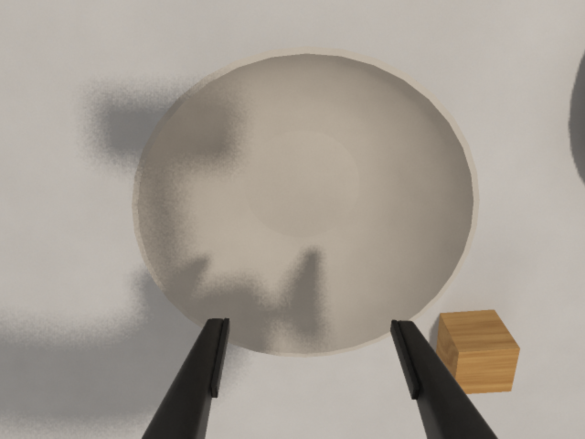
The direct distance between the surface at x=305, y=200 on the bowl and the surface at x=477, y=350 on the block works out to 6.1 inches.
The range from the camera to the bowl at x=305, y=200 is 11.3 inches.
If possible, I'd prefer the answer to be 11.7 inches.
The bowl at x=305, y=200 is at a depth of 11.3 inches.
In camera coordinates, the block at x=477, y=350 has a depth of 11.7 inches.
